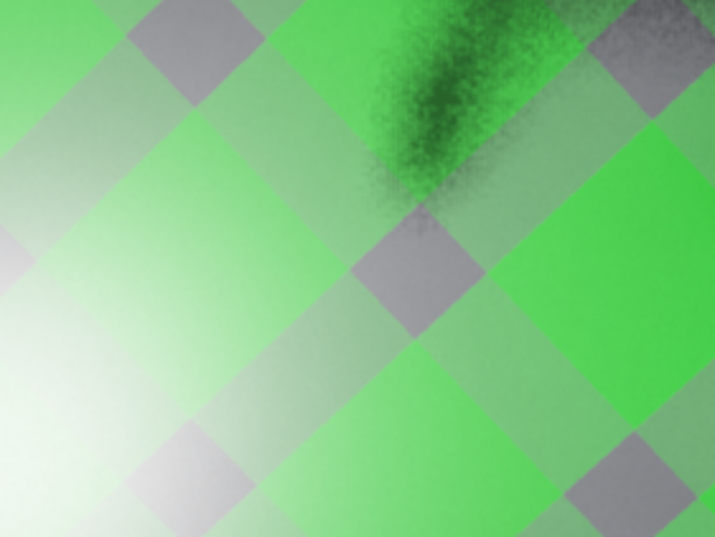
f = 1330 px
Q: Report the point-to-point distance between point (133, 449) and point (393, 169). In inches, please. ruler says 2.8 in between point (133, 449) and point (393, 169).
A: 2.8 in
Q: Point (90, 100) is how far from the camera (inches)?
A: 9.4 in
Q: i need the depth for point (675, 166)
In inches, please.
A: 9.6 in
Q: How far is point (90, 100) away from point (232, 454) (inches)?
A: 2.8 in
